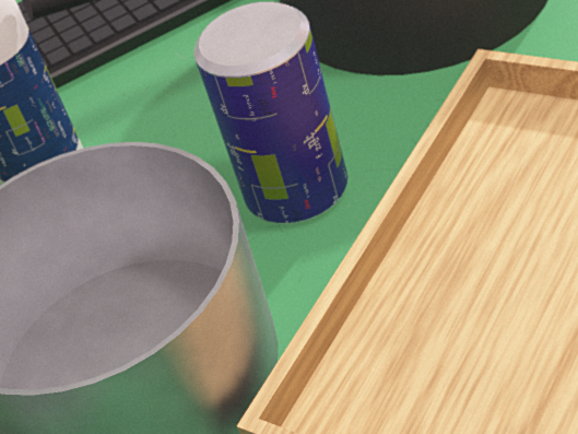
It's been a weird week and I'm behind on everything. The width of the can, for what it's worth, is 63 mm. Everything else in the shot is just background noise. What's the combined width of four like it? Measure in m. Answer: 0.252 m
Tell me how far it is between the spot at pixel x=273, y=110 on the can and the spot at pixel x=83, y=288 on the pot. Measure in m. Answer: Approximately 0.166 m
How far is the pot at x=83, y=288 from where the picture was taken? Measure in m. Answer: Approximately 0.664 m
